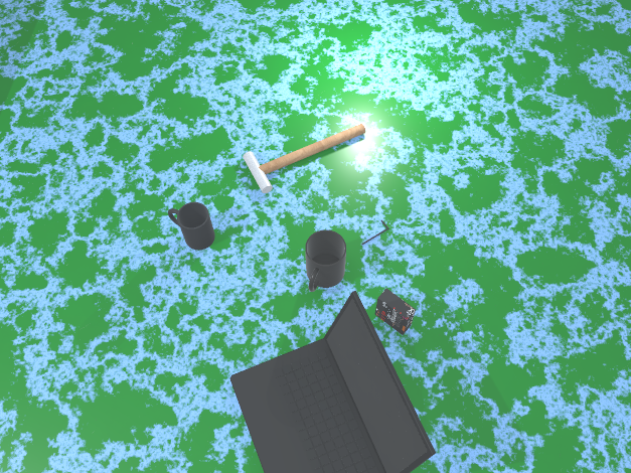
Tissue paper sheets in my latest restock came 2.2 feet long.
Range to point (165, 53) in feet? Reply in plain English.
Somewhere near 5.7 feet.
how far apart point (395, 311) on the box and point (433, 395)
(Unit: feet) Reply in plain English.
It comes to 0.6 feet.
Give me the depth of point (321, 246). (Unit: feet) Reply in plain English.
I'd estimate 4.6 feet.
